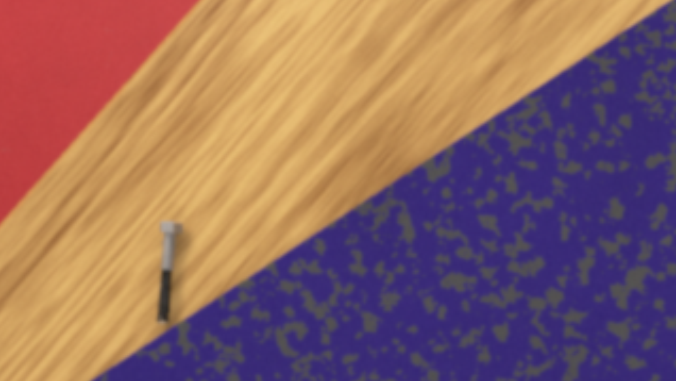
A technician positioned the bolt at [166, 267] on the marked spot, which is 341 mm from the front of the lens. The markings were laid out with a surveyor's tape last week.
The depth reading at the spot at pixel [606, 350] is 314 mm.
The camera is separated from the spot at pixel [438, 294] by 326 mm.
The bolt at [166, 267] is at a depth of 341 mm.
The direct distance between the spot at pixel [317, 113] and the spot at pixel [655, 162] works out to 133 mm.
